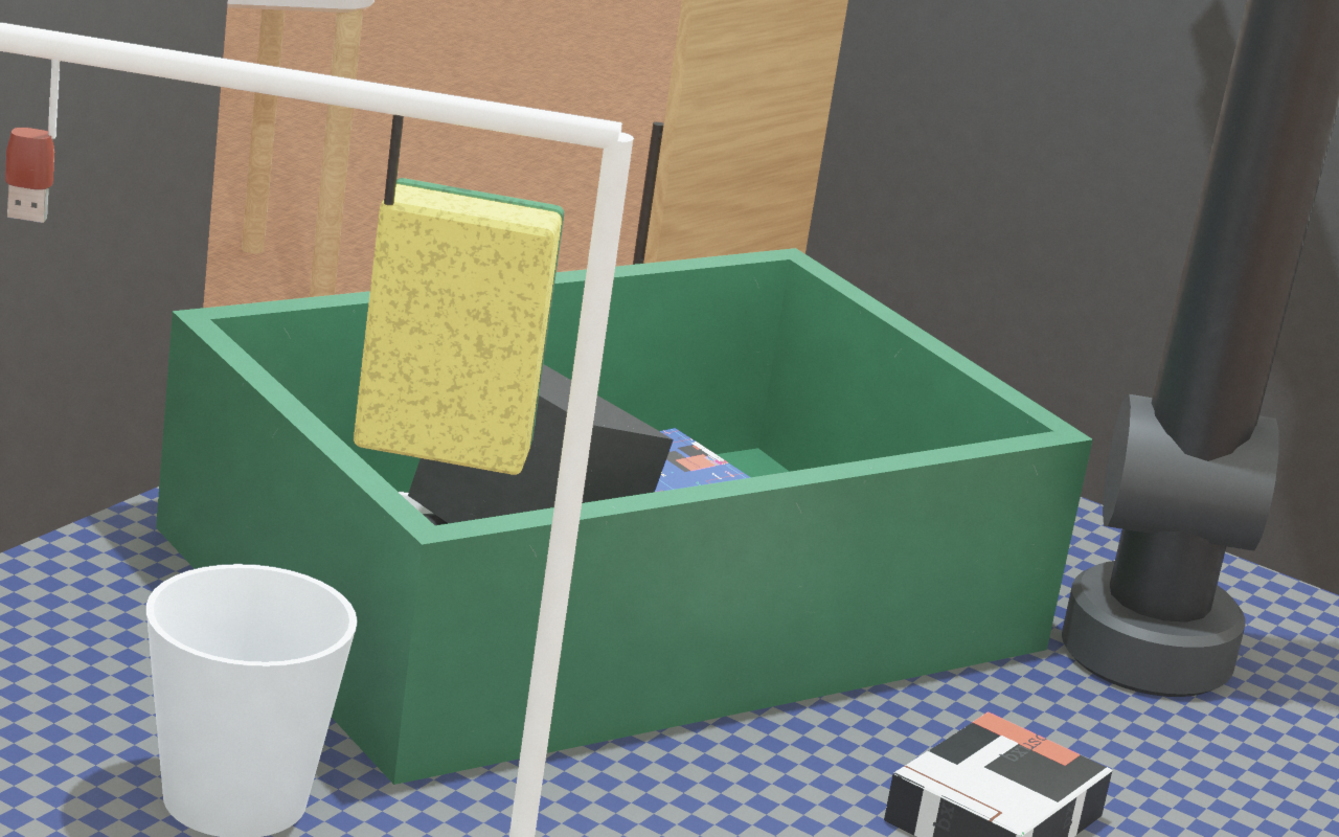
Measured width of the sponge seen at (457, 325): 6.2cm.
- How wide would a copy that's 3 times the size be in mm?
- 186 mm
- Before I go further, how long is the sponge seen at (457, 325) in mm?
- 96 mm
